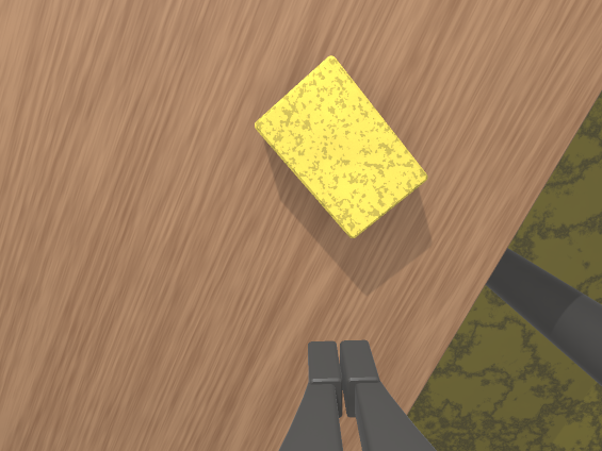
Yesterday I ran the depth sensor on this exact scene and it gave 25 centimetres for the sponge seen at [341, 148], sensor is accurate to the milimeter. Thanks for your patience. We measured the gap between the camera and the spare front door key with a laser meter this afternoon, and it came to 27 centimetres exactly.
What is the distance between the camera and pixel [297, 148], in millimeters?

Roughly 250 mm

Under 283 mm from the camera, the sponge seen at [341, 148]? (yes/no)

Yes

